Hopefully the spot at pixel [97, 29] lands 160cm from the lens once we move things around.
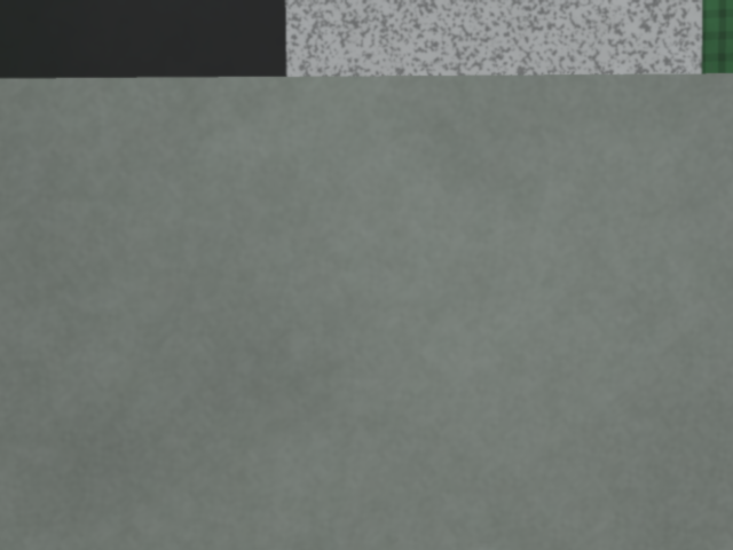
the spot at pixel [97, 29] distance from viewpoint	91cm
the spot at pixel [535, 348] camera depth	18cm
